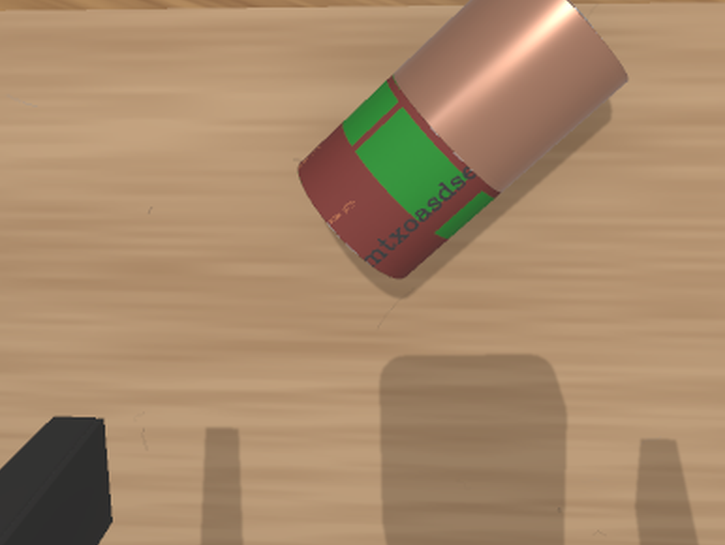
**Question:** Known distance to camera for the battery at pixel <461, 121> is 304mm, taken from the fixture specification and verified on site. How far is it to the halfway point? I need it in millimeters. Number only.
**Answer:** 152

